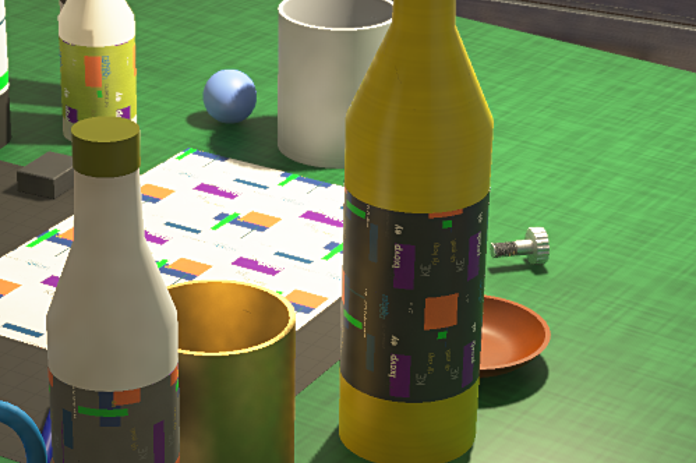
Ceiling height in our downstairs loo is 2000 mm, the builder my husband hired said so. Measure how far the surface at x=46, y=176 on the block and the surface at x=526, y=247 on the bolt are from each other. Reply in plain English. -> The Euclidean distance from the surface at x=46, y=176 on the block to the surface at x=526, y=247 on the bolt measures 331 mm.
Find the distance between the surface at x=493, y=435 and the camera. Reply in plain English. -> The depth of the surface at x=493, y=435 is 1132 mm.
